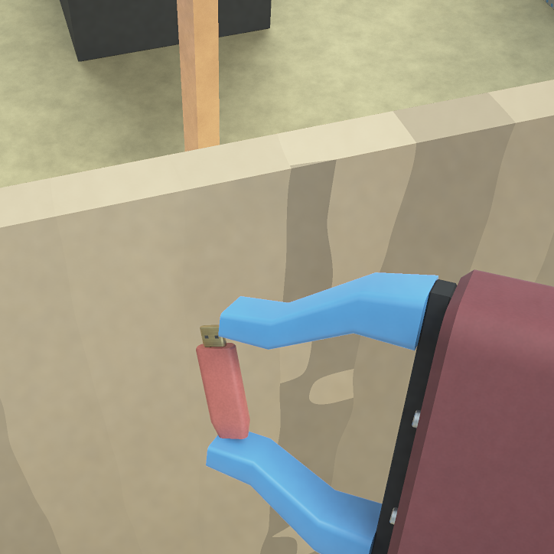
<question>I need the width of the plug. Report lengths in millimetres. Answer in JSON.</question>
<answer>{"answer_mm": 14}</answer>
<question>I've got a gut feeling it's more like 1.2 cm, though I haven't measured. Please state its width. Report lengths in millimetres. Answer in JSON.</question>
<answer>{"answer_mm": 14}</answer>
